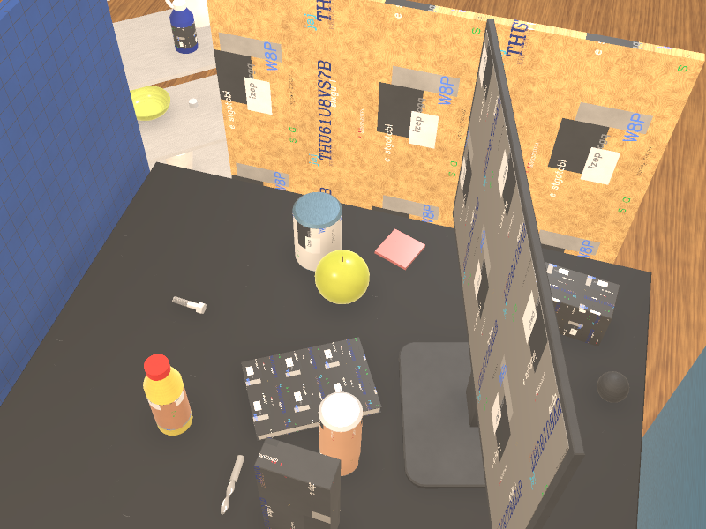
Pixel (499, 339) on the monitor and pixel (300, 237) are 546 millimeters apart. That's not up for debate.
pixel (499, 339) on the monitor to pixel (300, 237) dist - 546 millimeters
